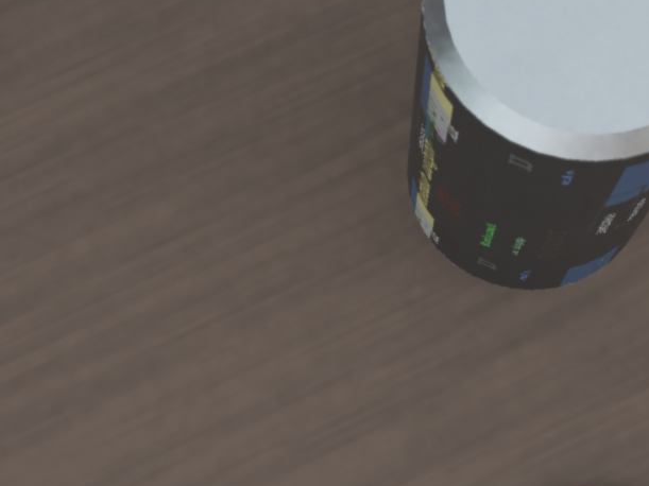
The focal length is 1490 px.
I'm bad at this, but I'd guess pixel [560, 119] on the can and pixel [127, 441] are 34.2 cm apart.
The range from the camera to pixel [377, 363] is 40 cm.
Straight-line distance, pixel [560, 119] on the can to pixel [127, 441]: 16.5 cm.
